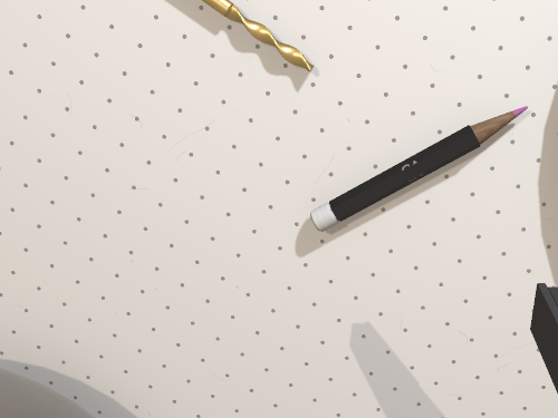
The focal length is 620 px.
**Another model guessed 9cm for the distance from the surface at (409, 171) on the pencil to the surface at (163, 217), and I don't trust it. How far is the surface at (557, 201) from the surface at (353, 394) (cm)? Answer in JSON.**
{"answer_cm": 12.3}

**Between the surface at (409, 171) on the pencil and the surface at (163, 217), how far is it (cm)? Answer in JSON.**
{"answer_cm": 10.6}

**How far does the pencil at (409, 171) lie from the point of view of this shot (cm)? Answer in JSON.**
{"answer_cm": 24}

